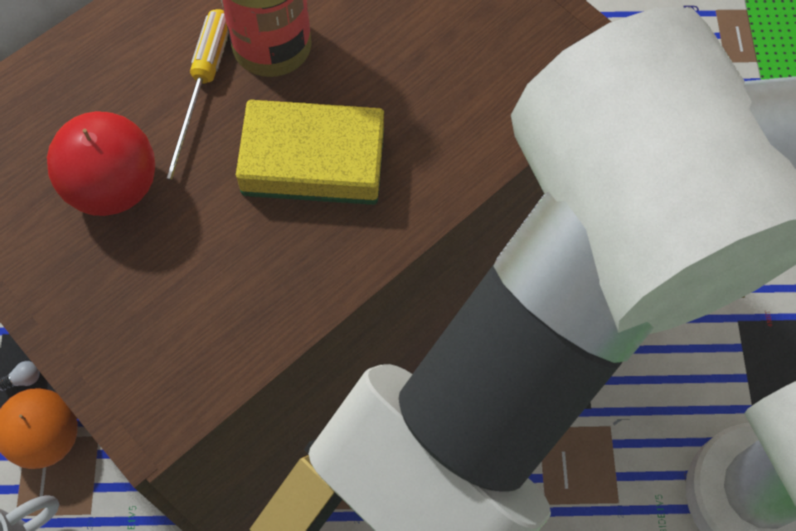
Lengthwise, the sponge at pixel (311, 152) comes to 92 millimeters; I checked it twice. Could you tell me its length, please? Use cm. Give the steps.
Real span = 9.2 cm (your figure)
There's nothing to calculate: the length is 9.2 cm.
